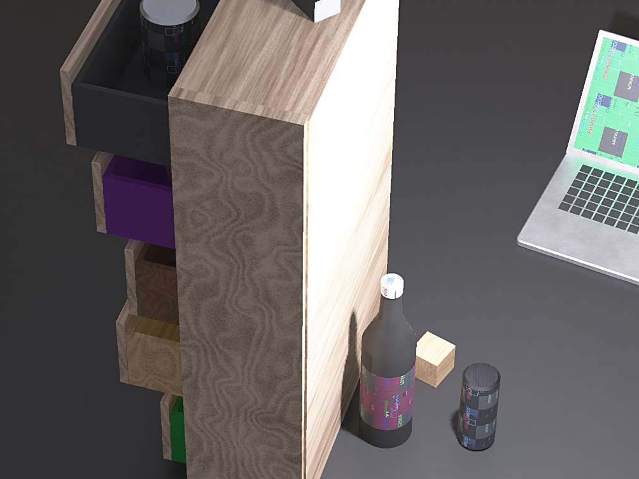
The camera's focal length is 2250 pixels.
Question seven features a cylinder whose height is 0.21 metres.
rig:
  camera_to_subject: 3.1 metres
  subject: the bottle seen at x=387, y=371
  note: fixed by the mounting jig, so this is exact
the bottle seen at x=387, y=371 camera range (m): 3.1
